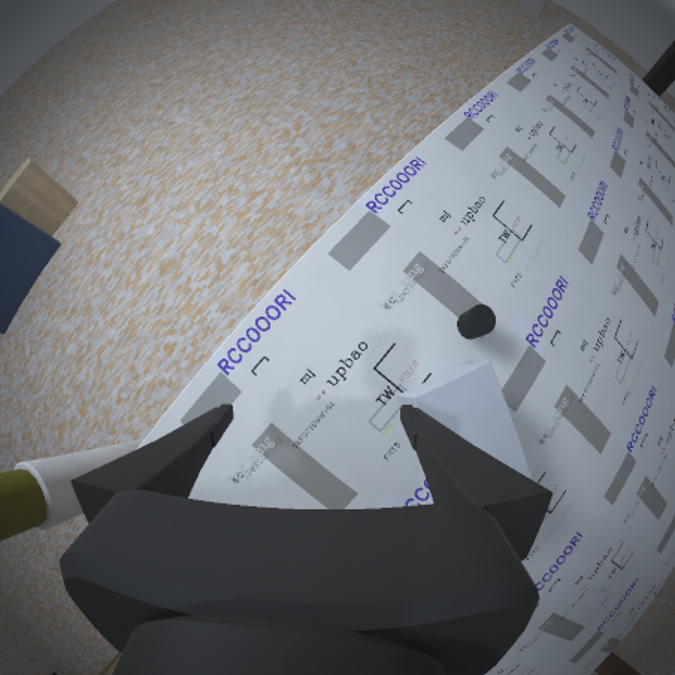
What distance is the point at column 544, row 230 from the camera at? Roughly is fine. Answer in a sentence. The distance from the camera to the point at column 544, row 230 is 32 centimetres.
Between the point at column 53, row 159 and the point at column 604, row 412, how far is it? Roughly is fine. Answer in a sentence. Taking depth into account, the point at column 604, row 412 and the point at column 53, row 159 are 242 centimetres apart.
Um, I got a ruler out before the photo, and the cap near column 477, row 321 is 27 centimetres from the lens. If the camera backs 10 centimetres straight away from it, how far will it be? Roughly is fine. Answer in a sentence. It works out to 37 centimetres.
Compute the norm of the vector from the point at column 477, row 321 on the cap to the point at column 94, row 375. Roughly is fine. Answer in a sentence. The 3D distance between the point at column 477, row 321 on the cap and the point at column 94, row 375 comes to 128 centimetres.
